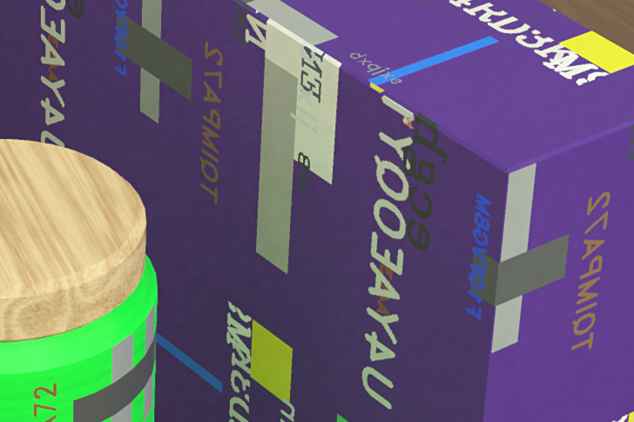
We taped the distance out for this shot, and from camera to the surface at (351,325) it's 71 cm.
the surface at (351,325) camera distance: 71 cm.
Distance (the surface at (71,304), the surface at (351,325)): 8.9 cm.
